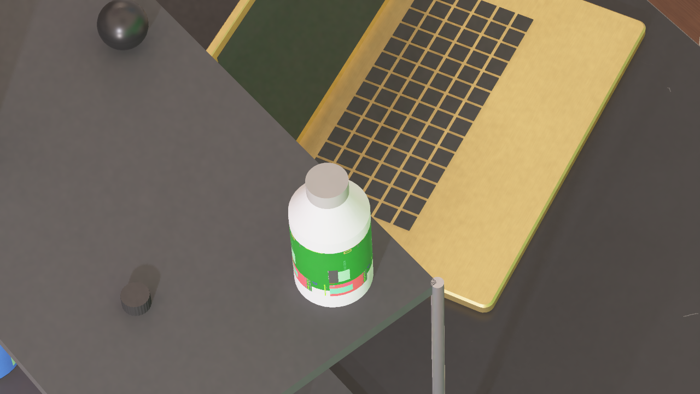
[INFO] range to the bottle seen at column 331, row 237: 6 ft
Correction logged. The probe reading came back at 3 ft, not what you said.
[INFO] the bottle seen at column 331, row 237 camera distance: 3 ft
